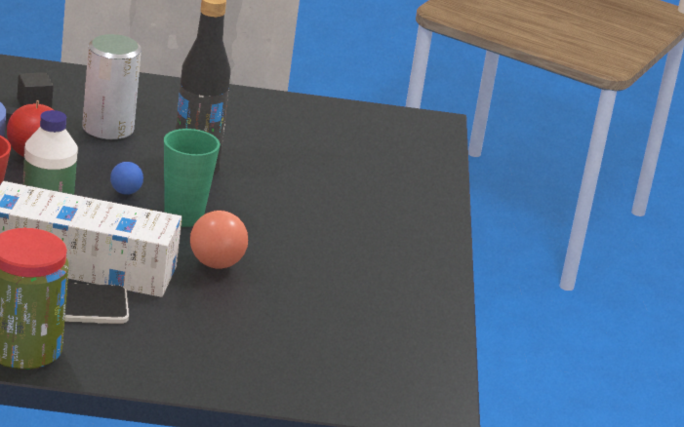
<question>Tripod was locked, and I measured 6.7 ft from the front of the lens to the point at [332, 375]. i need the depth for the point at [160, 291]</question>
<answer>~7 ft</answer>
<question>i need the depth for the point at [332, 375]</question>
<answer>6.7 ft</answer>
